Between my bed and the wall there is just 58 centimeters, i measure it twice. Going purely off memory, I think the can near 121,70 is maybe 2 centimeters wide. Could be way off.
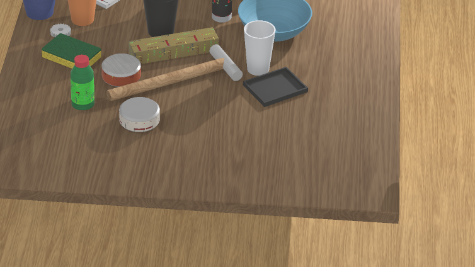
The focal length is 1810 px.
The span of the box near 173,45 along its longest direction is 20 centimeters.
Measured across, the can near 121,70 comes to 8 centimeters.
